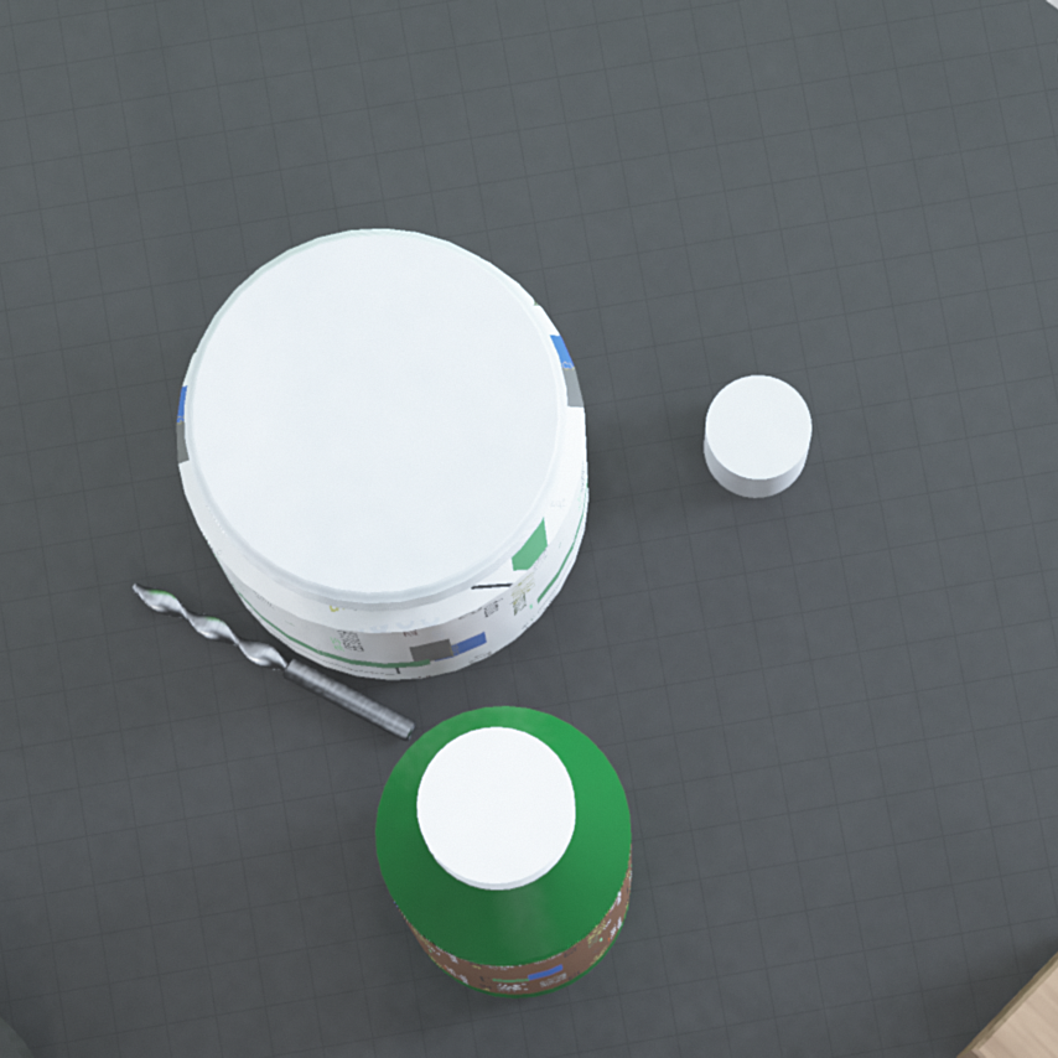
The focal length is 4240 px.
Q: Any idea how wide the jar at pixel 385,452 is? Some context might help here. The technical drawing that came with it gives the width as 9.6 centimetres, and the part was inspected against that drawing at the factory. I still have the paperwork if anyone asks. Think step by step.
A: True size ≈ 9.6 cm, as given
There's nothing to calculate: the width is 9.6 cm.
